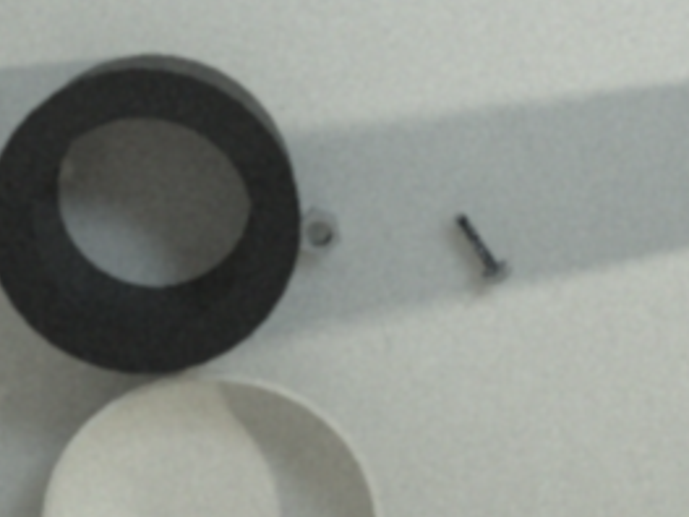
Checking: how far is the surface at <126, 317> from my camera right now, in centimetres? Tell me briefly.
It's 37 centimeters away.
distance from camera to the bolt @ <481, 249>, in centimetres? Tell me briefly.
Close to 41 centimeters.
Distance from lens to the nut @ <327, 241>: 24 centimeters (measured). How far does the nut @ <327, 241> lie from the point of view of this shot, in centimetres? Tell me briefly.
From what you told me, 24 centimeters.
